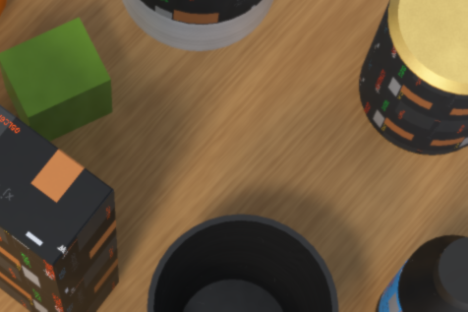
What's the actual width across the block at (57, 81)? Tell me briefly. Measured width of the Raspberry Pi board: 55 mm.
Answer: About 51 mm across.
